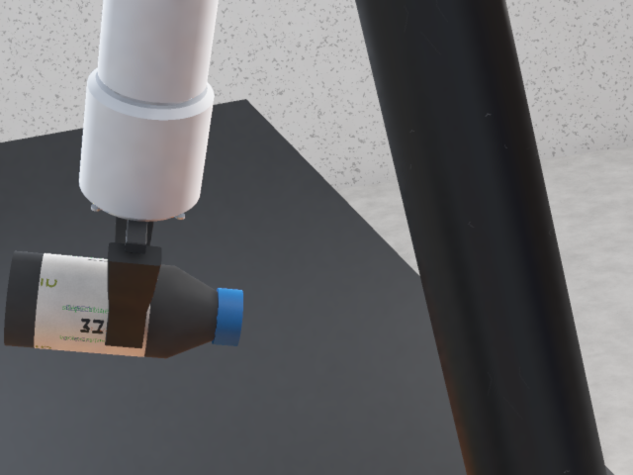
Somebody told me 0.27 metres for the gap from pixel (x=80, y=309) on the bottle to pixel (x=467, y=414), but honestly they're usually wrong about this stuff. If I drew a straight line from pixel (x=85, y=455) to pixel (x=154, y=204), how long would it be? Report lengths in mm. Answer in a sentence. The Euclidean distance from pixel (x=85, y=455) to pixel (x=154, y=204) measures 369 mm.
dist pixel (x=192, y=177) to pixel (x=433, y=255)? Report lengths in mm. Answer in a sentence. From pixel (x=192, y=177) to pixel (x=433, y=255) it is 204 mm.
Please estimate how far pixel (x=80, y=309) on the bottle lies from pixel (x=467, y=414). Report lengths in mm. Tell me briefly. Straight-line distance, pixel (x=80, y=309) on the bottle to pixel (x=467, y=414): 263 mm.
